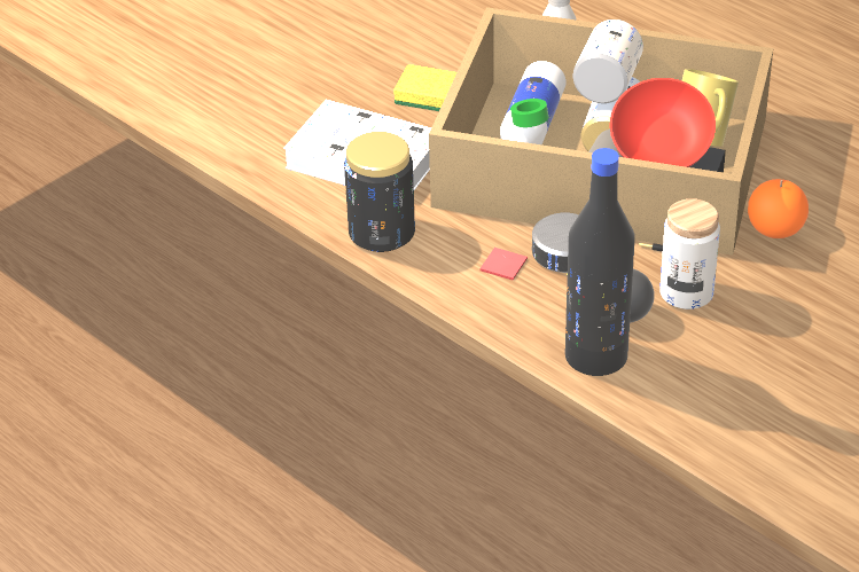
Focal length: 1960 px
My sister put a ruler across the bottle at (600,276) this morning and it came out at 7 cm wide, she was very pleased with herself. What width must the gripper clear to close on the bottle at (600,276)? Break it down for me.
Real span = 7.0 cm (as stated)
There's nothing to calculate: the width is 7.0 cm.
